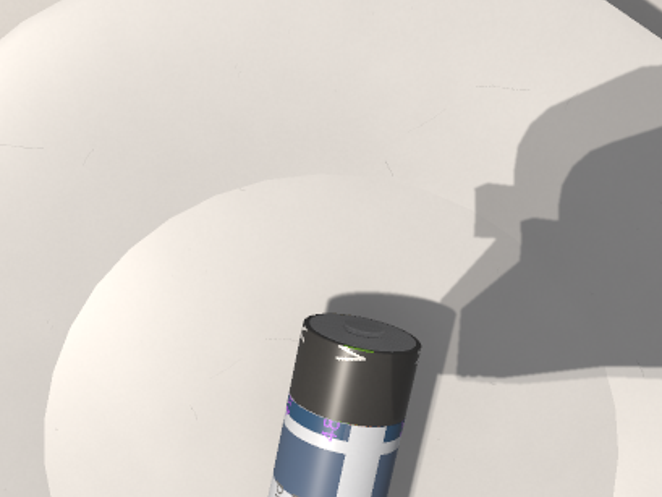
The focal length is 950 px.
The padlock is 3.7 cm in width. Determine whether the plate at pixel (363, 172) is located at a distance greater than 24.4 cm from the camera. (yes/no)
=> No.
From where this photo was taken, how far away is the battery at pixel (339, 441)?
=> 19.5 cm.
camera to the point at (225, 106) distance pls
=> 20.3 cm.
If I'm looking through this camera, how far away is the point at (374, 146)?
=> 20.7 cm.
